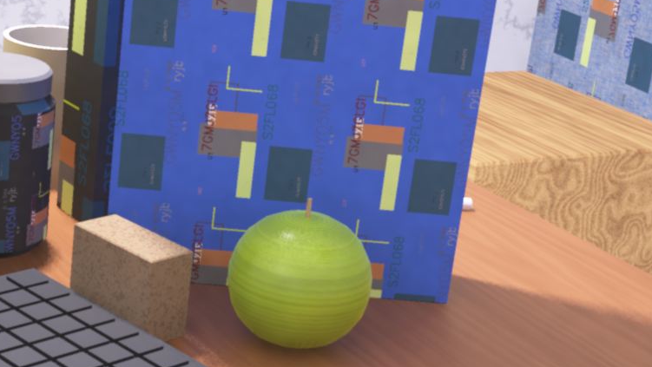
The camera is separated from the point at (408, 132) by 79.5 centimetres.
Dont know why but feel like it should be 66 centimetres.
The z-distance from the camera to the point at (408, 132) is 79.5 centimetres.
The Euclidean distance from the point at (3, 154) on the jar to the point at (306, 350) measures 20.6 centimetres.
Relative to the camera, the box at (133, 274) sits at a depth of 71.7 centimetres.
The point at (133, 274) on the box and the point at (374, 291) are 16.8 centimetres apart.
